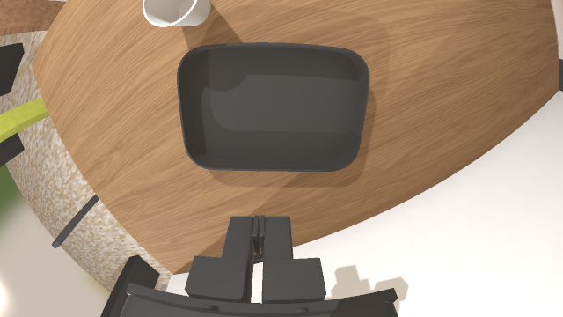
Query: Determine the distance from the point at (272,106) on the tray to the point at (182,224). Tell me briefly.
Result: About 0.368 metres.
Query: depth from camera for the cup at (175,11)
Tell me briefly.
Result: The camera is 0.25 metres from the cup at (175,11).
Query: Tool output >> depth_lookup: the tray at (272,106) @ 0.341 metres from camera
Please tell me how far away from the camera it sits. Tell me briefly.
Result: Based on your figure, 0.341 metres.
